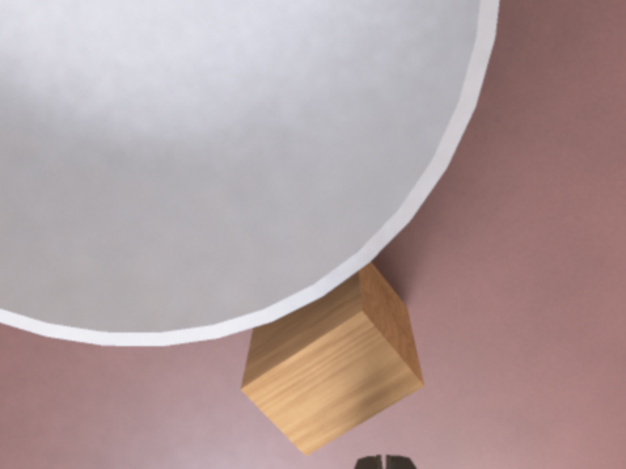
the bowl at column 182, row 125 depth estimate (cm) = 13.9
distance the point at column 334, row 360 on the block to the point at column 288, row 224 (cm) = 2.9
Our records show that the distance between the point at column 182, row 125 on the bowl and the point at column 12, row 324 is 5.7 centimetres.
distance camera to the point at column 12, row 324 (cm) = 14.2
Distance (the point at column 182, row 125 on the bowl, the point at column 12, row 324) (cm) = 5.7
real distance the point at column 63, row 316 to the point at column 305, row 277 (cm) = 5.3
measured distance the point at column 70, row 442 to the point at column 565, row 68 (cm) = 16.9
